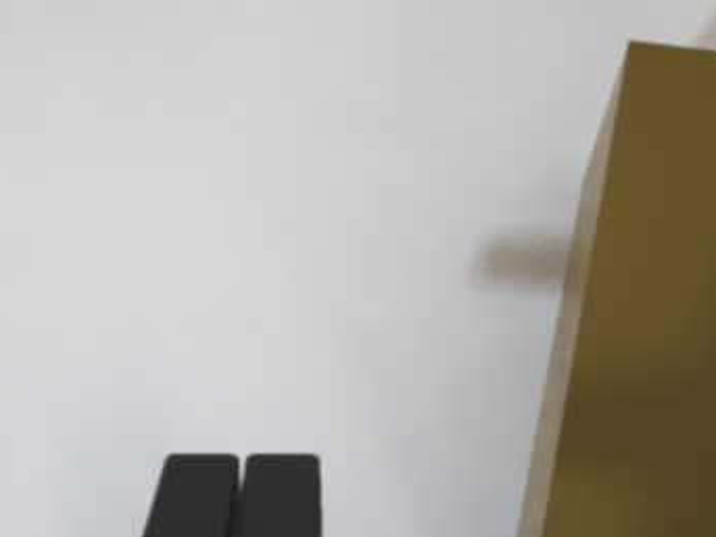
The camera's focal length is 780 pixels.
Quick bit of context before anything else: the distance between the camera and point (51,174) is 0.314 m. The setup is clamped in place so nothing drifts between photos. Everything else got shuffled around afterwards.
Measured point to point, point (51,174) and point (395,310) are 0.156 m apart.
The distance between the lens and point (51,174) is 0.314 m.
